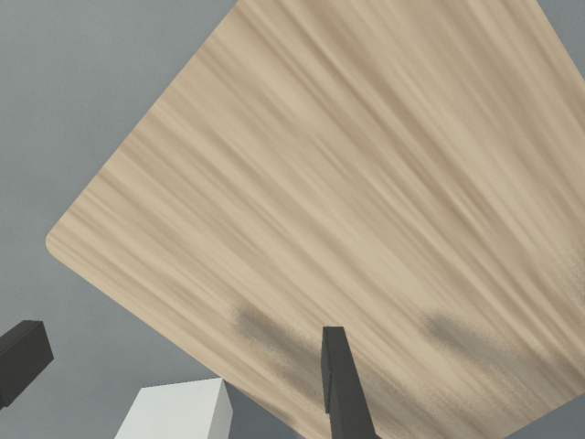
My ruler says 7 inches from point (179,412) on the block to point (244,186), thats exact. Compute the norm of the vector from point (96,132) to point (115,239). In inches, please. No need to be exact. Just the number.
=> 3
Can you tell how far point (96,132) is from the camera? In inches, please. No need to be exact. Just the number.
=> 8
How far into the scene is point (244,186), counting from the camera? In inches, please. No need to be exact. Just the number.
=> 8
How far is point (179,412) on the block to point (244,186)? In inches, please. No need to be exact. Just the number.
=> 7
